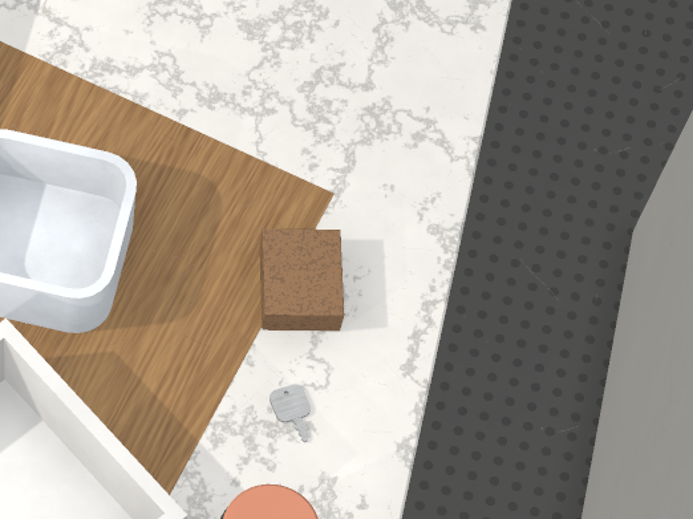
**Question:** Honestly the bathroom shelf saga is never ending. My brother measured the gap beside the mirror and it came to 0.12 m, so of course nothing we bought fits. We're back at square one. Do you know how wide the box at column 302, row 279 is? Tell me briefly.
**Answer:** Roughly 0.06 m.

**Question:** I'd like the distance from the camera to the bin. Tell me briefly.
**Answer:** 1.84 m, roughly.

